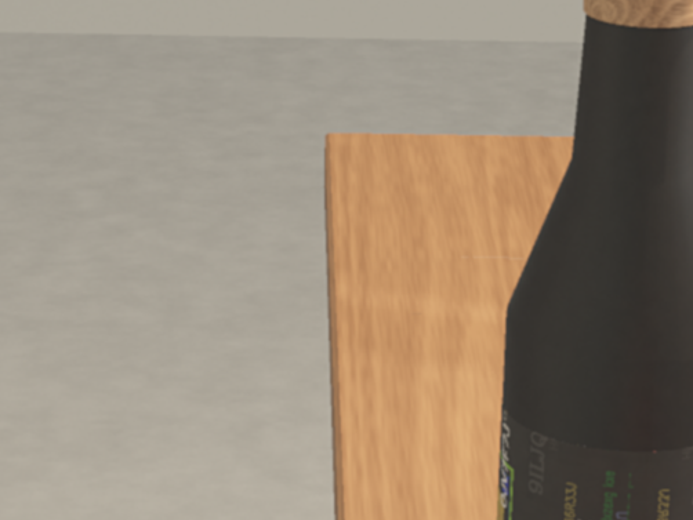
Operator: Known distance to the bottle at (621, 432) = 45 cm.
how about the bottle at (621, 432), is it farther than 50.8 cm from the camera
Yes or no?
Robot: No
